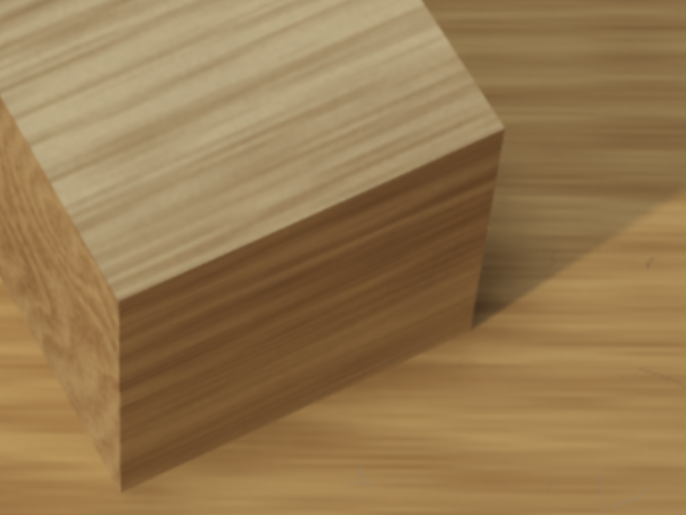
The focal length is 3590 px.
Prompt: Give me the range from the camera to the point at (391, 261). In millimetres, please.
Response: 382

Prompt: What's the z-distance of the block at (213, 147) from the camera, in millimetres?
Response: 367

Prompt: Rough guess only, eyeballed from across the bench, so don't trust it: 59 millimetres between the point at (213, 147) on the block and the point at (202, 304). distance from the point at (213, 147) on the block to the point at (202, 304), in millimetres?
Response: 16

